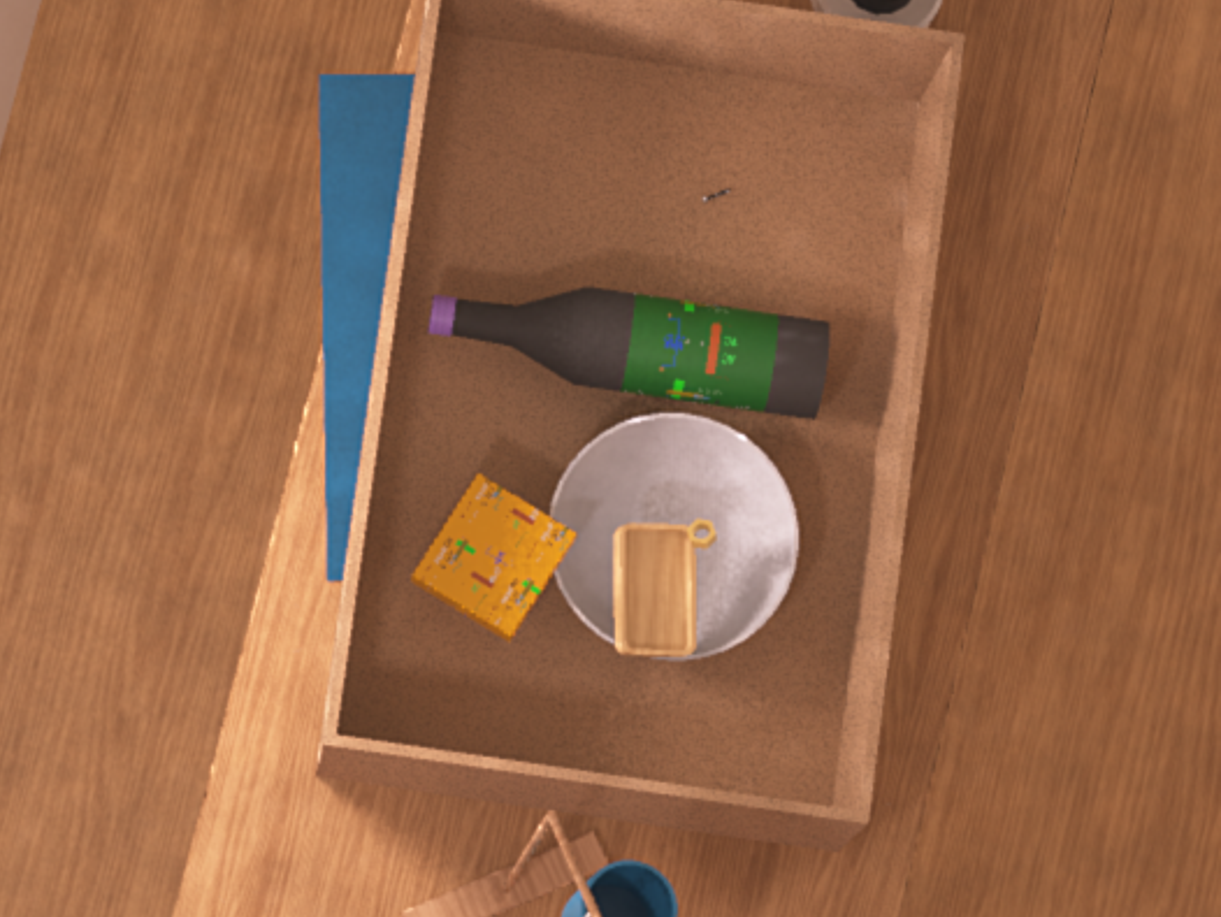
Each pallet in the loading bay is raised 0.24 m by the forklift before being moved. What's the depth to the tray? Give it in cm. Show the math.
True size ≈ 6.1 cm
Endpoints: (616, 589), (695, 589)
Size in the image = 695 - 616 = 79 px
Focal length ≈ 5220 px
Depth = focal length · true size / size in the image = 5220 · 6.1 / 79 = 403.1 cm
